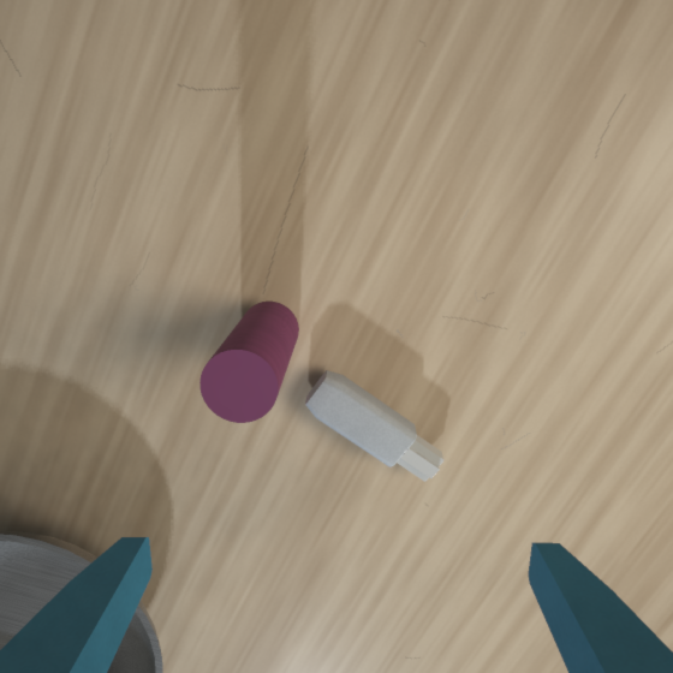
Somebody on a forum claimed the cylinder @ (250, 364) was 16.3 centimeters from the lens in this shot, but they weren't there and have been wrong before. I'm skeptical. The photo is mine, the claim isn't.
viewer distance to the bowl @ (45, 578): 23.7 centimeters.
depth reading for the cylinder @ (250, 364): 14.9 centimeters.
